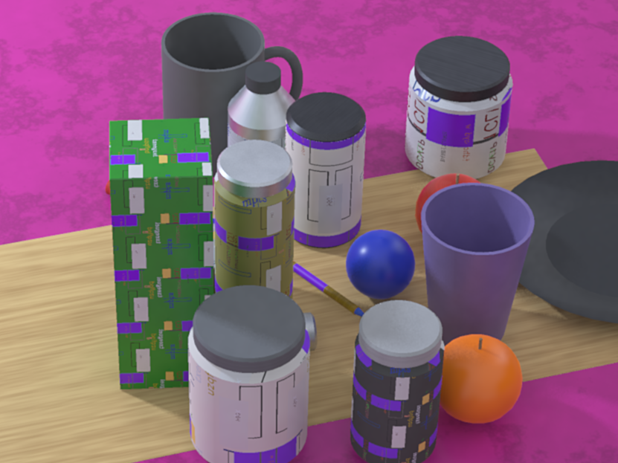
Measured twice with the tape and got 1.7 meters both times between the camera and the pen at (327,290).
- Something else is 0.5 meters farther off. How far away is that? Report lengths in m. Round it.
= 2.2
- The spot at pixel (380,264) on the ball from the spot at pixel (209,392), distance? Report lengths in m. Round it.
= 0.2
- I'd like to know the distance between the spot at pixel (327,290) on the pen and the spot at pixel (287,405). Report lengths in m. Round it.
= 0.2
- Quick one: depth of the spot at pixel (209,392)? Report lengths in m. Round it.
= 1.5
